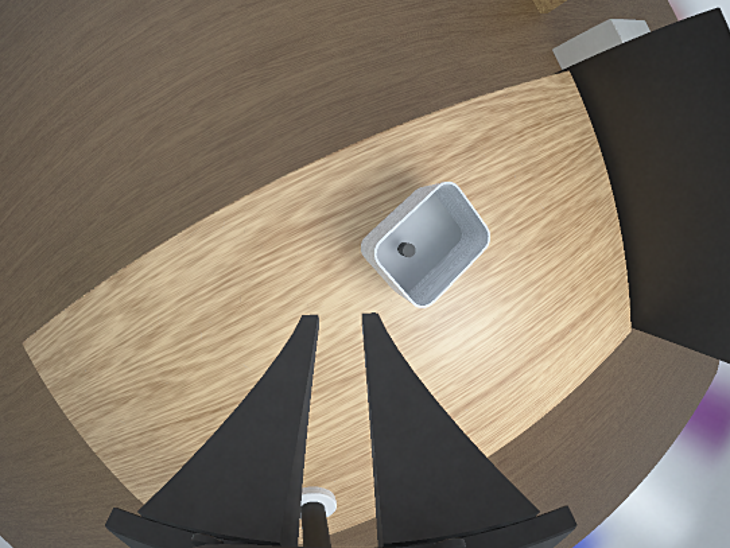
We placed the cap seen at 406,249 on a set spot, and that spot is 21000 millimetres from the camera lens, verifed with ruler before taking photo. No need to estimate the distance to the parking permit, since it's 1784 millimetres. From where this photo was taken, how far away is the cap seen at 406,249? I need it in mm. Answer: It looks closer to 422 millimetres, so I'd double-check that 21000 millimetres.
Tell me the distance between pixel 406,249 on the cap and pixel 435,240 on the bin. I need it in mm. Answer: 59 millimetres
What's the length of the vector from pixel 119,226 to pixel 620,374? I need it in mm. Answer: 2852 millimetres
